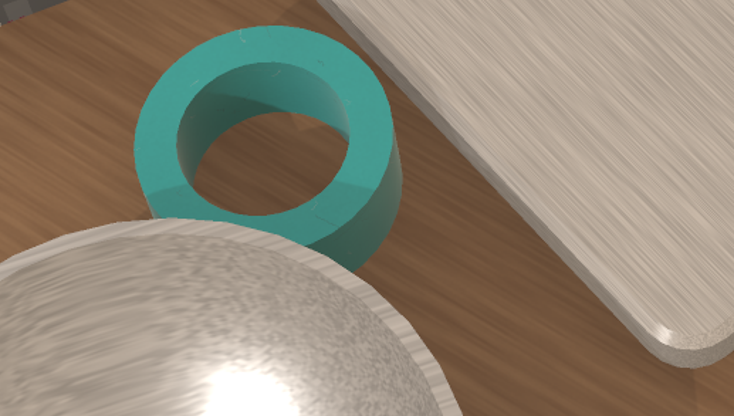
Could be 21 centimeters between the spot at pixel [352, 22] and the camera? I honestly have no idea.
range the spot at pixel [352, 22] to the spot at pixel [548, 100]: 4.2 centimeters
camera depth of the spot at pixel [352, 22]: 50.2 centimeters
